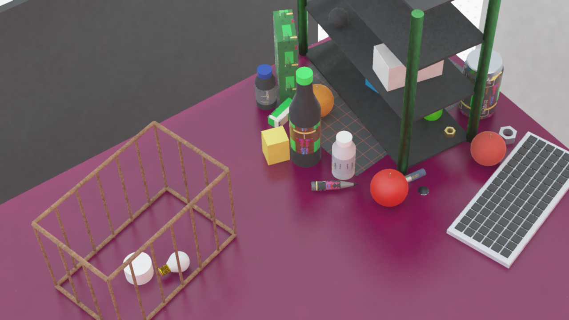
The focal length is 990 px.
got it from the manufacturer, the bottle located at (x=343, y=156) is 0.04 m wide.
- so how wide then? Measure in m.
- 0.04 m
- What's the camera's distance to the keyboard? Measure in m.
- Depth: 1.7 m.
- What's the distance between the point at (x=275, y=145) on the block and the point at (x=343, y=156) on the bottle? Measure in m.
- 0.13 m
